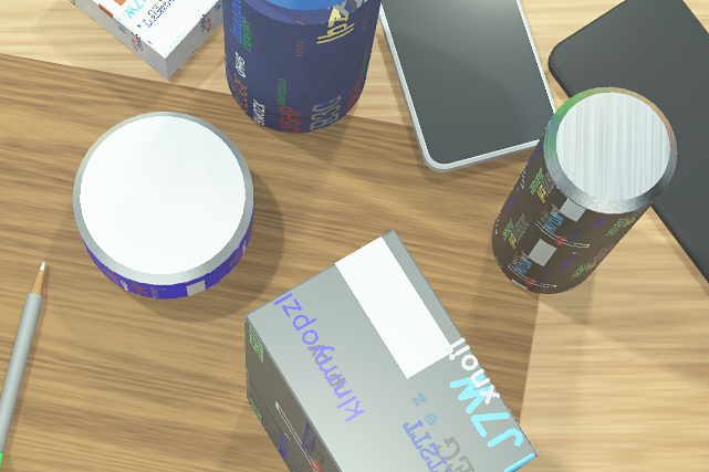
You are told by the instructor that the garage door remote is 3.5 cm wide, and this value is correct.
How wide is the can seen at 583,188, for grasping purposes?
Around 5 cm, I'd say.

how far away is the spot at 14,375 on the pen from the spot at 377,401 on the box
Around 23.1 cm, point to point.

